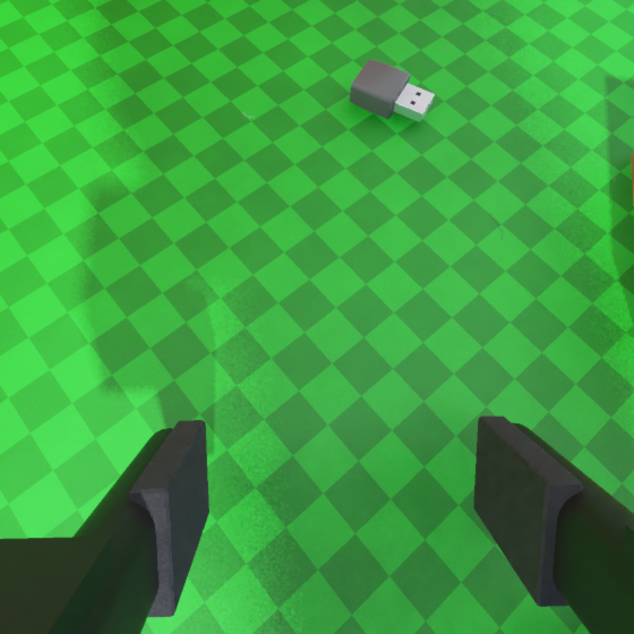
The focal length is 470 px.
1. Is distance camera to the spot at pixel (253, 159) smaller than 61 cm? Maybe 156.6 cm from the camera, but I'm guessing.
Yes.
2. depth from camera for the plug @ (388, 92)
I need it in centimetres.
17.8 cm.
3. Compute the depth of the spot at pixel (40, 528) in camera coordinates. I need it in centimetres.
12.7 cm.
